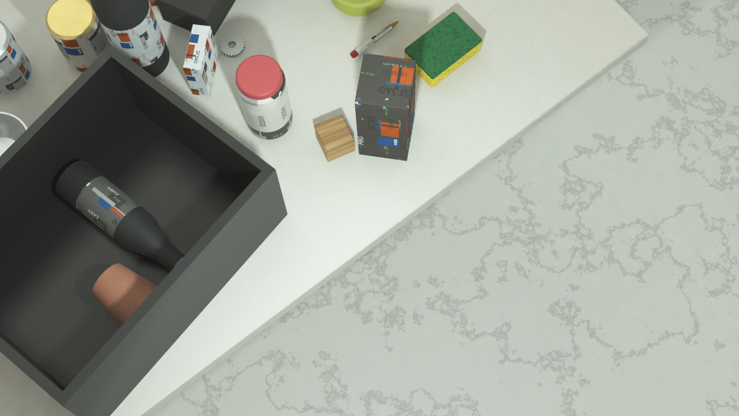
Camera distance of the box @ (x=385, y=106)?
4.9 feet
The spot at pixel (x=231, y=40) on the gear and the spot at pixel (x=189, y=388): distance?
2.7 feet
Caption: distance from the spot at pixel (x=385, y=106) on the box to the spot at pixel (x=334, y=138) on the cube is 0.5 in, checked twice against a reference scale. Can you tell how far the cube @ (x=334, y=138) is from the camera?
5.3 feet
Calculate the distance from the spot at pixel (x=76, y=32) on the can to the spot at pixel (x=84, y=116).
0.4 feet
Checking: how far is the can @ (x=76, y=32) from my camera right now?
5.3 feet
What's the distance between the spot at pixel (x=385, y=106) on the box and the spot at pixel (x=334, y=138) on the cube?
Roughly 0.5 feet. The 0.5 in figure must have the wrong number or unit.
